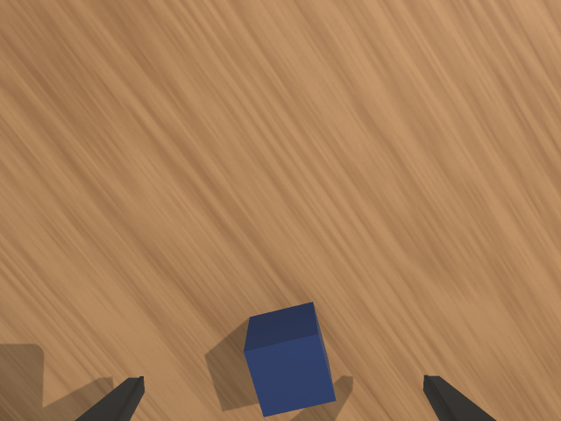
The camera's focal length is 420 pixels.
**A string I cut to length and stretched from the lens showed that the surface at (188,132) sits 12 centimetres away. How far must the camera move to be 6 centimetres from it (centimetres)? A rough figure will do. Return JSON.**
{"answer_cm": 6}

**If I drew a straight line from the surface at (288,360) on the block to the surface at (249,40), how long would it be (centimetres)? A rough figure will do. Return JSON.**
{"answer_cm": 9}

